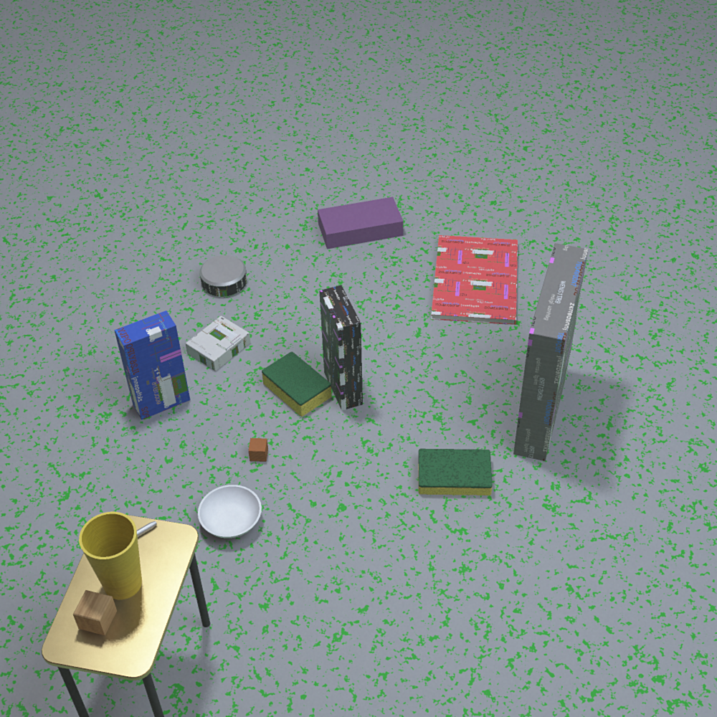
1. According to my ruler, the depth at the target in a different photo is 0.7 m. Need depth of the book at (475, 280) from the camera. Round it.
About 2 m
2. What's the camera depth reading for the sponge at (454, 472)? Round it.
About 1.7 m
